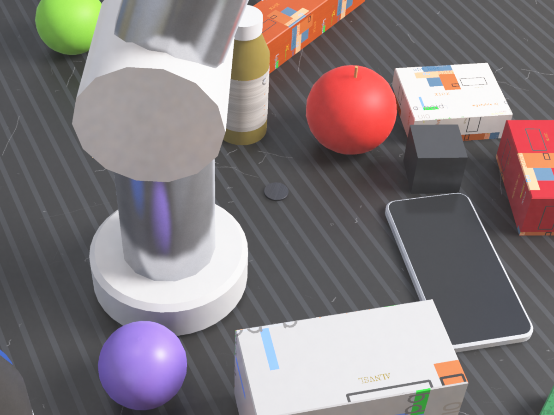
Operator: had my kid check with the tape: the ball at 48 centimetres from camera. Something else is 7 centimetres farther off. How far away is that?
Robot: That comes to 55 centimetres.
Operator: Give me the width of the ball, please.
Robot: 4.6 centimetres wide.
